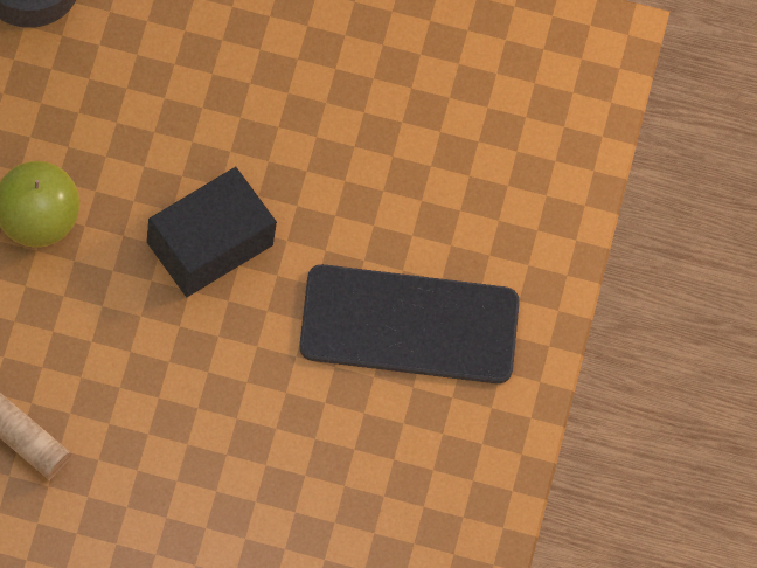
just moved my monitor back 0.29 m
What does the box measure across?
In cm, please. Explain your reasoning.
Depth: about 277.3 cm
Endpoints: (162, 261), (261, 201)
Size in the image = sqrt((261 - 162)^2 + (261 - 201)^2) = 116 px
Focal length: about 3910 px
True size = depth * size in the image / focal length = 277.3 * 116 / 3910 = 8.2 cm
